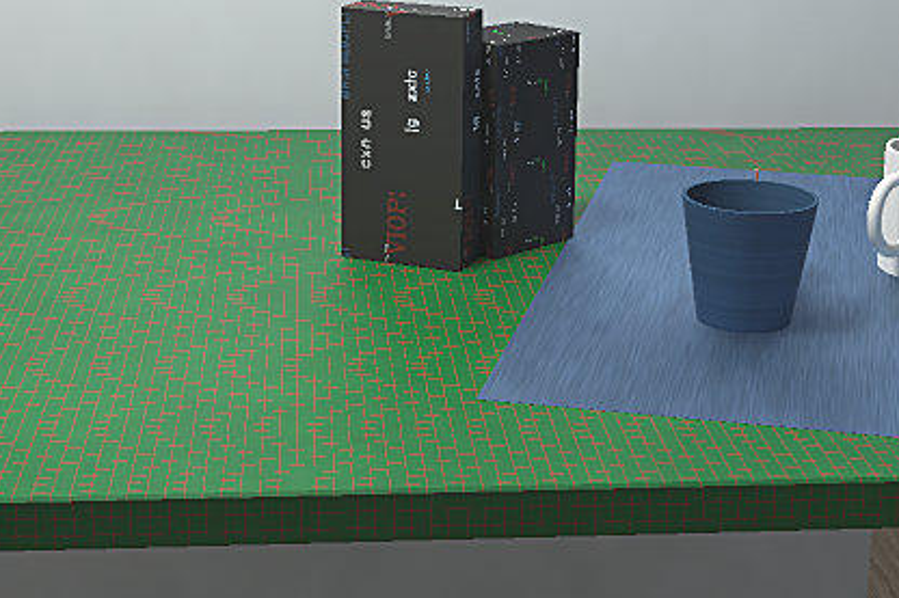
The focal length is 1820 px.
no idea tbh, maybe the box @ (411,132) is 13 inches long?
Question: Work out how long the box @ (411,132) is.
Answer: approx. 7.5 inches

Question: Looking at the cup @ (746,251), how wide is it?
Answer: approx. 2.9 inches

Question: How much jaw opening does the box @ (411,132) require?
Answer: approx. 4 inches

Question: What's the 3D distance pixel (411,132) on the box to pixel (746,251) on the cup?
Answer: approx. 10.6 inches

